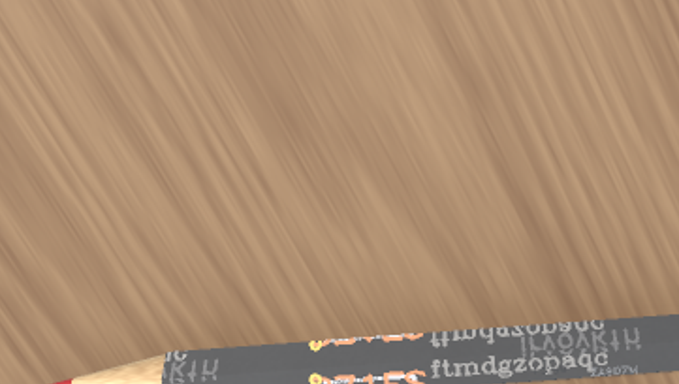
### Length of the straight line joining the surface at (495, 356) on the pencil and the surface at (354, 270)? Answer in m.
0.022 m.

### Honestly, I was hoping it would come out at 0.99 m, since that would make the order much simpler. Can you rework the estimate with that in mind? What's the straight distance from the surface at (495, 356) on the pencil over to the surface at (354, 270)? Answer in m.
0.022 m.

